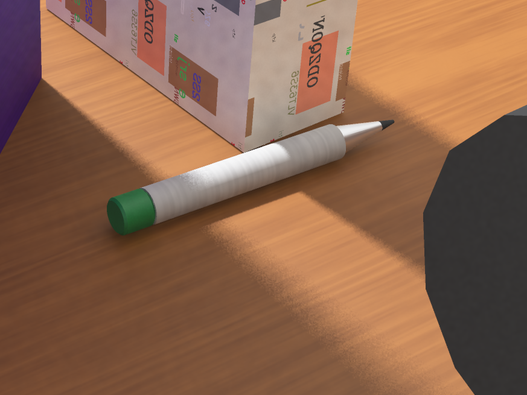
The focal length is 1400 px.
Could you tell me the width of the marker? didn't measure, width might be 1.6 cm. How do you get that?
Depth ~ 57.5 cm
Endpoints: (245, 153), (257, 187)
Size in pixels = sqrt((257 - 245)**2 + (187 - 153)**2) = 36 px
True size = depth * size in pixels / focal length = 57.5 * 36 / 1400 = 1.5 cm
